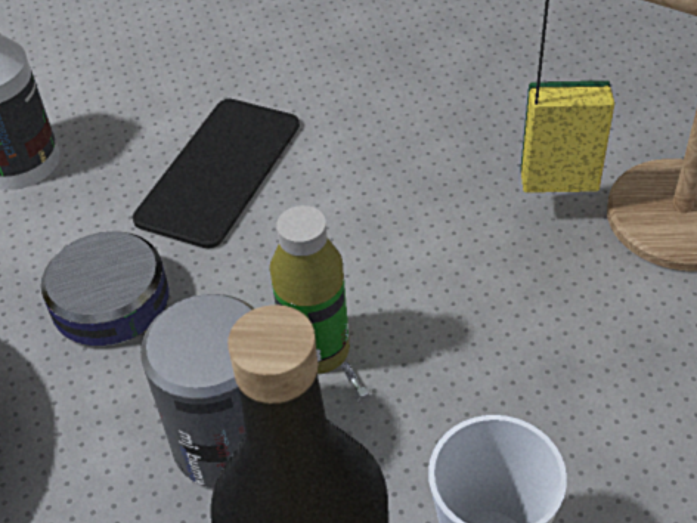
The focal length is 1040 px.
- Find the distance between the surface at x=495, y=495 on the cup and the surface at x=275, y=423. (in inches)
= 11.4
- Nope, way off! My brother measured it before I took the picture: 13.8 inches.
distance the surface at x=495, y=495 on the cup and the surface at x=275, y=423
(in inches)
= 13.8
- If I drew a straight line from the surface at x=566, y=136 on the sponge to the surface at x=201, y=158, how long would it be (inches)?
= 14.3
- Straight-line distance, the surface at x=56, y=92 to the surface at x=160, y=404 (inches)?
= 20.3
